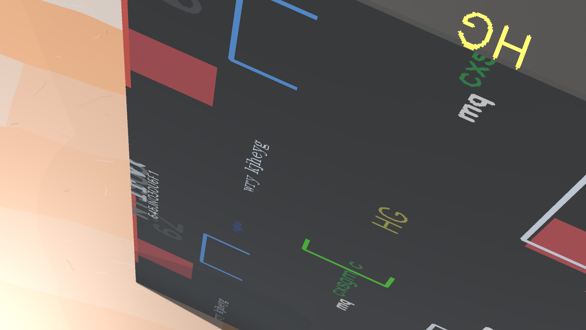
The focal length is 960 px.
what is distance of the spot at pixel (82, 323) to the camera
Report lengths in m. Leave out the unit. 0.454
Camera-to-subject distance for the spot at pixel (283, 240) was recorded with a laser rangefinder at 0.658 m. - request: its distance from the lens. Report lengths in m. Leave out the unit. 0.658
